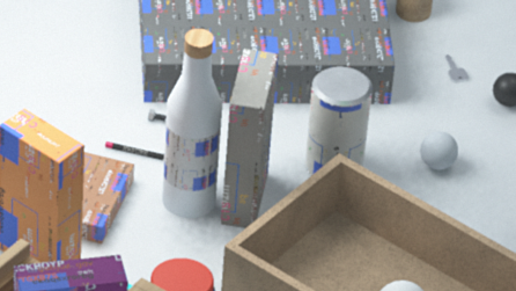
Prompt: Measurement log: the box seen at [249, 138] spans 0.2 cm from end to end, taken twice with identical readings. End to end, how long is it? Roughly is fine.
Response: That 0.2 cm doesn't fit this picture. I'd estimate 0.2 metres.

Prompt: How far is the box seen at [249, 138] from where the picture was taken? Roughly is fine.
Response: 3.4 metres

